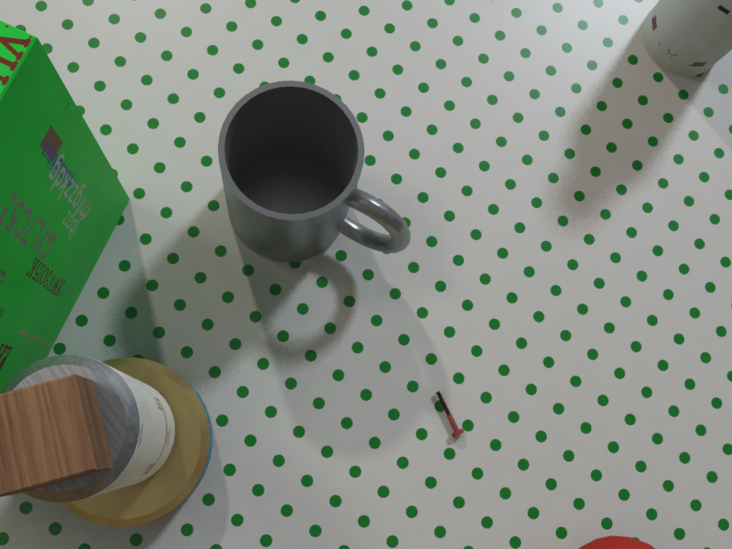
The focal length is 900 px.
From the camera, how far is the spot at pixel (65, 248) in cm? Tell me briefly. Its depth is about 43.7 cm.
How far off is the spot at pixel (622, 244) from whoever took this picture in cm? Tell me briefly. That's 53.7 cm.
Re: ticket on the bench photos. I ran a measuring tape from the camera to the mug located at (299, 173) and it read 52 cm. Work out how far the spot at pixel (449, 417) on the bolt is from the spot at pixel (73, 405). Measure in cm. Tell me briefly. It comes to 25.6 cm.
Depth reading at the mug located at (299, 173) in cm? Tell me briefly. It's 52 cm away.
